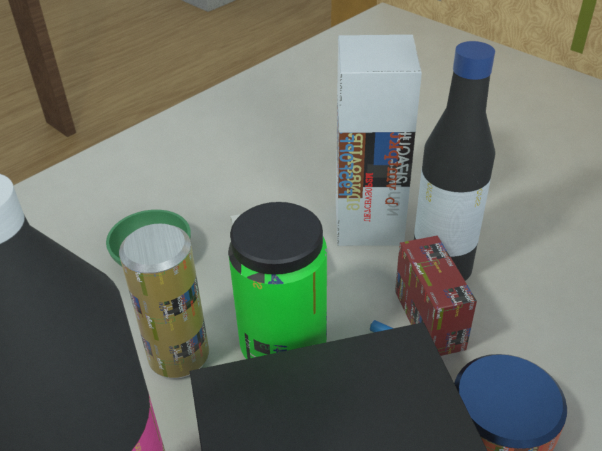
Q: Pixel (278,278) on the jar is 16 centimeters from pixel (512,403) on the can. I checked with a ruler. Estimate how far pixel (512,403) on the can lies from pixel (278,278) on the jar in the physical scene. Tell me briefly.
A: Based on your figure, 16 centimeters.
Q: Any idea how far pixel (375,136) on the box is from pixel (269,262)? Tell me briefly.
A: Straight line: 14.5 centimeters.
